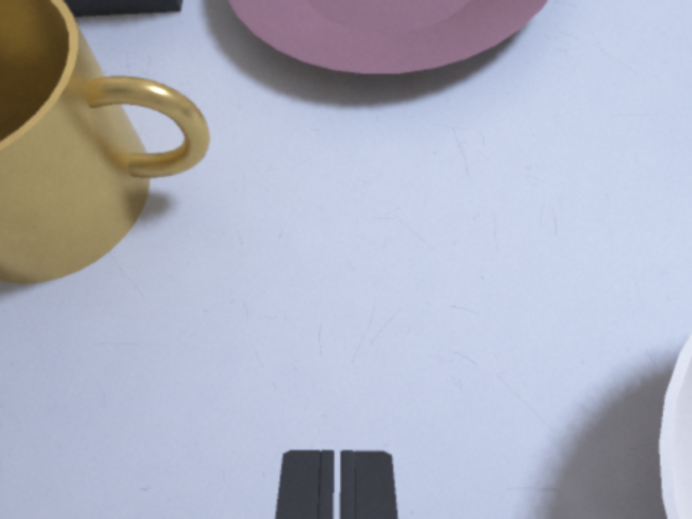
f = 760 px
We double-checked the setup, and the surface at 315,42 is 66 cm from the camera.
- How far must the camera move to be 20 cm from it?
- 46 cm
